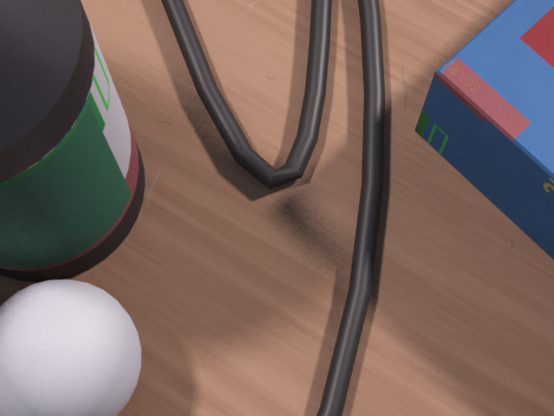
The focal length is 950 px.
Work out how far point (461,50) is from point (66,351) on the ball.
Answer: 13.6 centimeters
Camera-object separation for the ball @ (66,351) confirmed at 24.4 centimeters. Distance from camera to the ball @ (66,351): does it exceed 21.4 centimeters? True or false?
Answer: True
